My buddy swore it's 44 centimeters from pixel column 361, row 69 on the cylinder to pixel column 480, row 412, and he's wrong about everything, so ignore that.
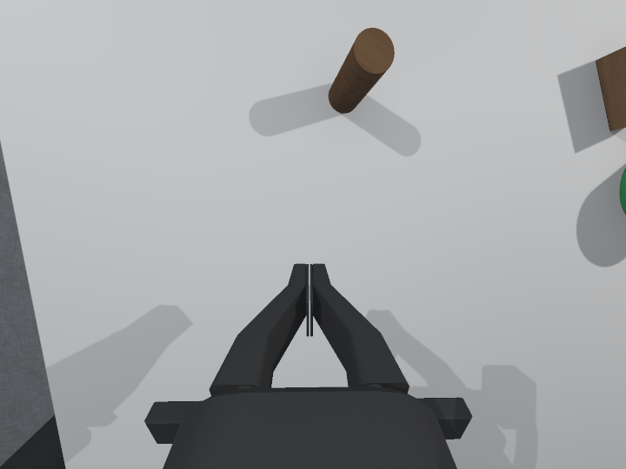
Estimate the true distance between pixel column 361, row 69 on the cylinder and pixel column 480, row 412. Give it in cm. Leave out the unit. 35.9
